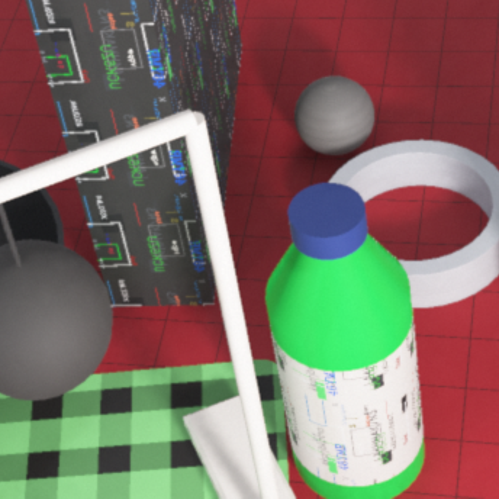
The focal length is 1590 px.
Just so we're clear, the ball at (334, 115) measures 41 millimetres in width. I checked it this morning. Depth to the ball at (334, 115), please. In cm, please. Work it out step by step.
Actual span = 4.1 cm (from the question)
Edge pixels: (295, 115), (373, 115)
Span in the image = 373 - 295 = 78 px
Depth = focal length × actual span / span in the image = 1590 × 4.1 / 78 = 83.6 cm
